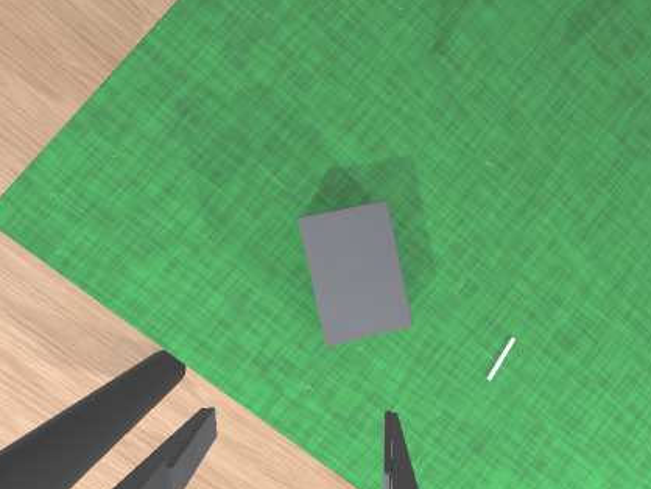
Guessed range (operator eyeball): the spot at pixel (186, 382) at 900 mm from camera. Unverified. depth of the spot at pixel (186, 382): approximately 1103 mm
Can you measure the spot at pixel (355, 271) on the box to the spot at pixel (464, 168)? approximately 161 mm
